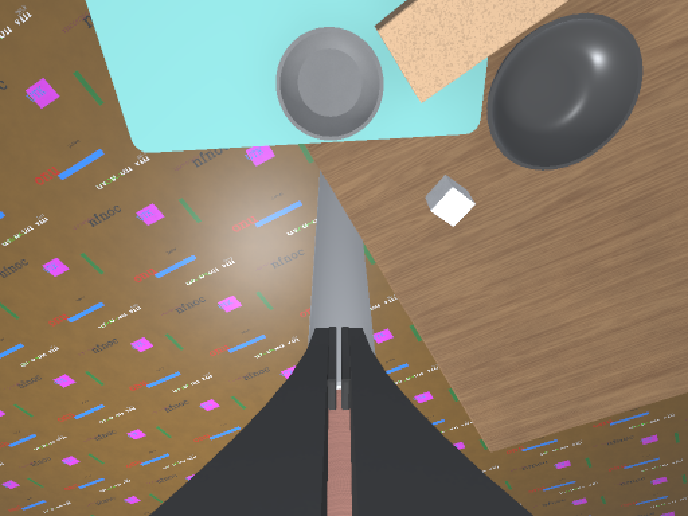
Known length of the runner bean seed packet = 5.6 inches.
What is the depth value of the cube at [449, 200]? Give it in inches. roughly 13.8 inches
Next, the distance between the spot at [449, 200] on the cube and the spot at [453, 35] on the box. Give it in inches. roughly 4.8 inches
